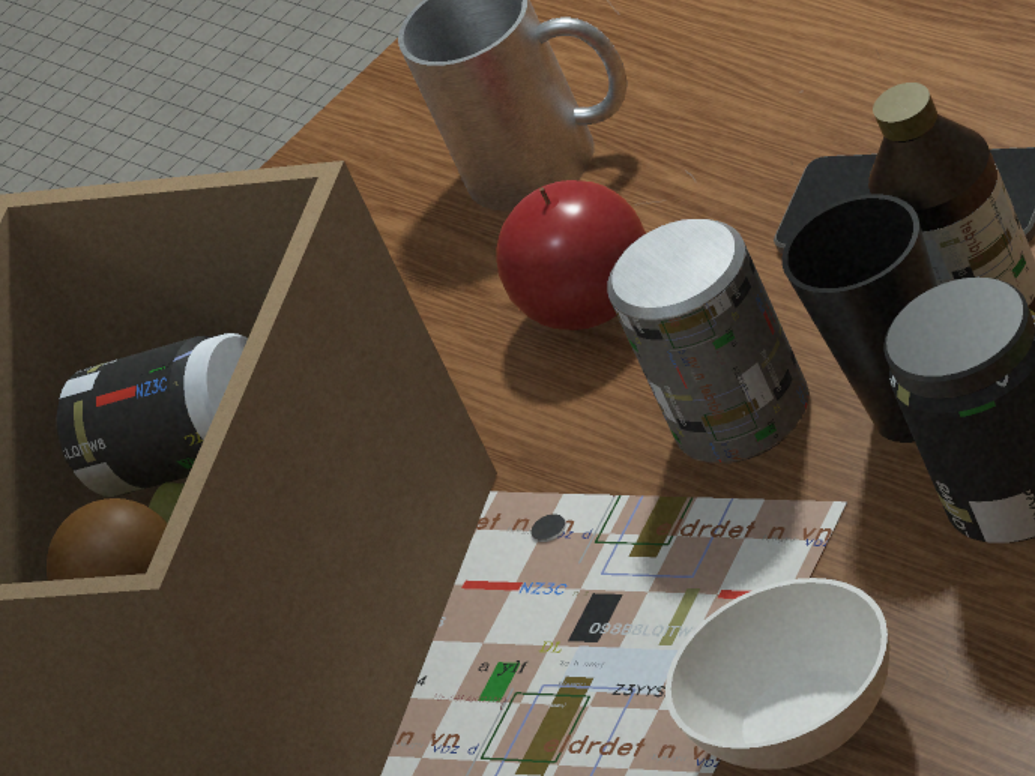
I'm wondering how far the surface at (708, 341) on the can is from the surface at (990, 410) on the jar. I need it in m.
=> 0.19 metres
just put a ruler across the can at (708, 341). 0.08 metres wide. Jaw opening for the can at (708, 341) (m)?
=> 0.08 metres
